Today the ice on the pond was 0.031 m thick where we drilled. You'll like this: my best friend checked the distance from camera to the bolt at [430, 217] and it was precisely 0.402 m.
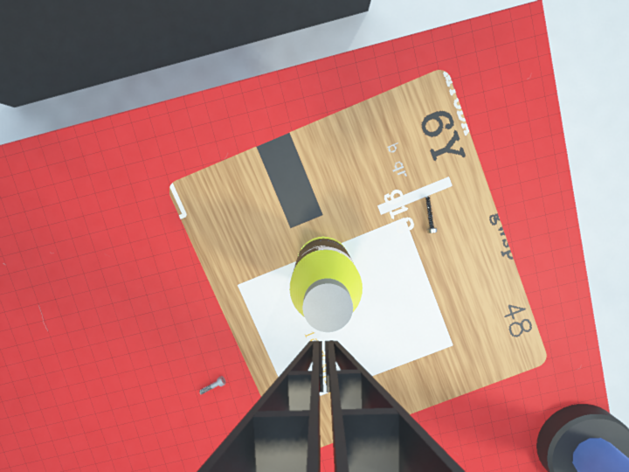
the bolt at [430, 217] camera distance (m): 0.402
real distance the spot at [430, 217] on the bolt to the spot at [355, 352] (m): 0.192
